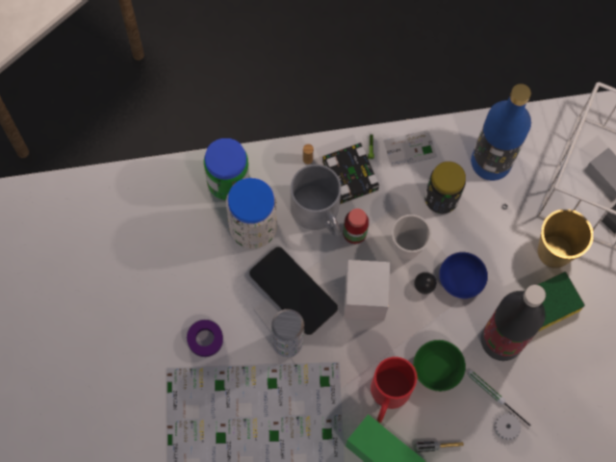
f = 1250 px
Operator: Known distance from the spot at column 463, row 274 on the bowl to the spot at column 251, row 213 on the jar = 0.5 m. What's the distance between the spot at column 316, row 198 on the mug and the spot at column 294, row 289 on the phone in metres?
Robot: around 0.22 m
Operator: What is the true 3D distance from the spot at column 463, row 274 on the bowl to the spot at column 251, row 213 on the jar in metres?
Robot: 0.5 m
